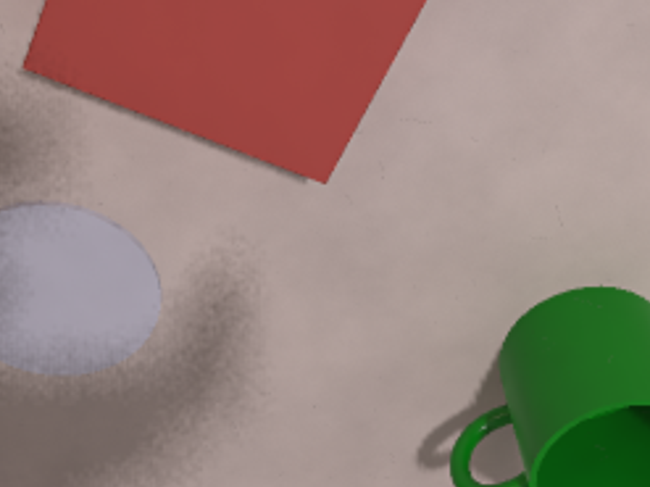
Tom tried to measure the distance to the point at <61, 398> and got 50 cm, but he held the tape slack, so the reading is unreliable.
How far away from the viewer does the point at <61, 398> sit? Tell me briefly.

I'd say 53.8 cm.

